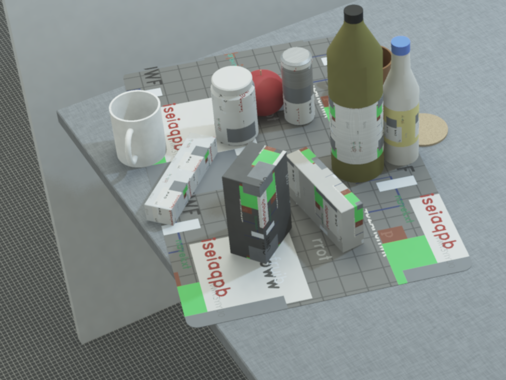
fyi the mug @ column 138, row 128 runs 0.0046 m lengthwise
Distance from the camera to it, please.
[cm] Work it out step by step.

0.0046 m can't be right, so I'll go by the picture.
True span ≈ 12.9 cm
Opposite edges: (132, 90), (143, 166)
Span in pixels = sqrt((143 - 132)^2 + (166 - 90)^2) = 77 px
Focal length ≈ 1420 px
Distance from the camera = focal length * true span / span in pixels = 1420 * 12.9 / 77 = 237.9 cm
